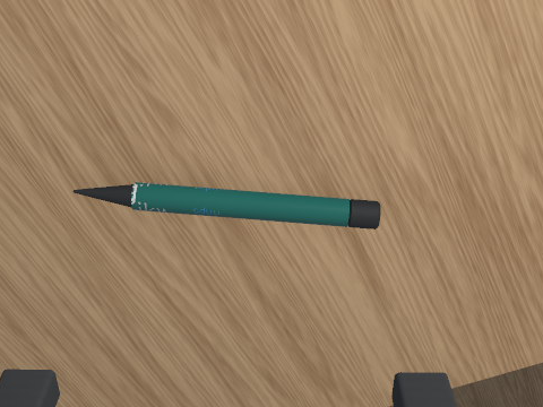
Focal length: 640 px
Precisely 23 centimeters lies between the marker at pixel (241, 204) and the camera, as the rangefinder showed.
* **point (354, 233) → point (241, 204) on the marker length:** 5 centimeters.
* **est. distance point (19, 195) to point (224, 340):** 10 centimeters.
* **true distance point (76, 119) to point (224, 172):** 6 centimeters.
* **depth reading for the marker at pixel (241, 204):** 23 centimeters.
